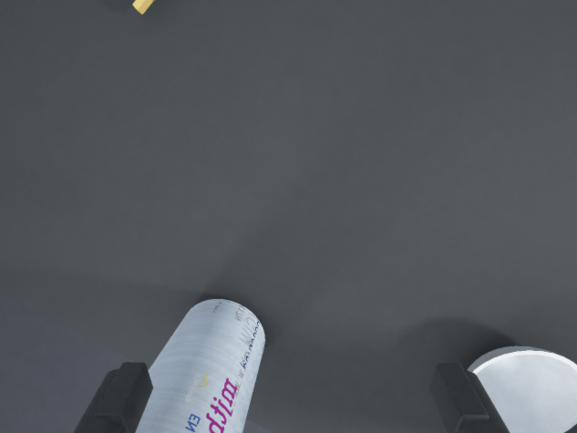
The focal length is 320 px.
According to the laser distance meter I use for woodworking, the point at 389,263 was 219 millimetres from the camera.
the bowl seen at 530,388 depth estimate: 234 millimetres
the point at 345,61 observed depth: 182 millimetres
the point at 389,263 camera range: 219 millimetres
